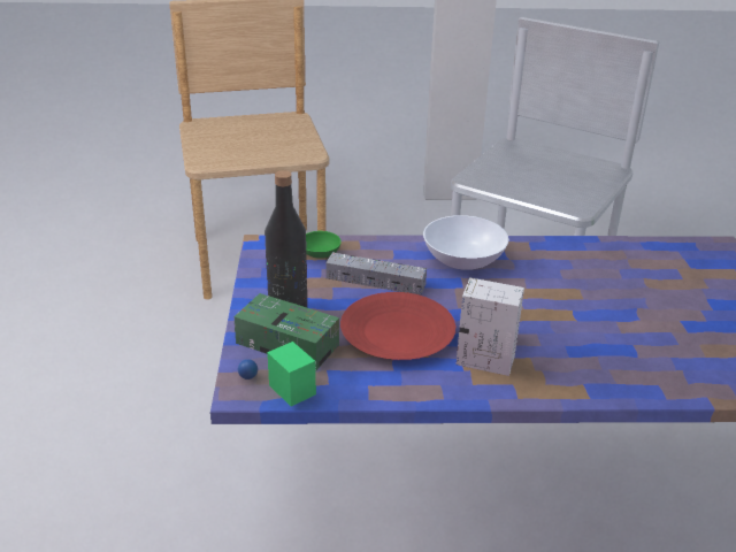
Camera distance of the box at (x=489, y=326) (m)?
around 1.48m

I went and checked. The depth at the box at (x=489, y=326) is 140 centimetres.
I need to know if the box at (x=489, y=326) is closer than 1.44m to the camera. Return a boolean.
true

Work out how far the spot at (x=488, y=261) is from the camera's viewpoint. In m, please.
around 1.68m

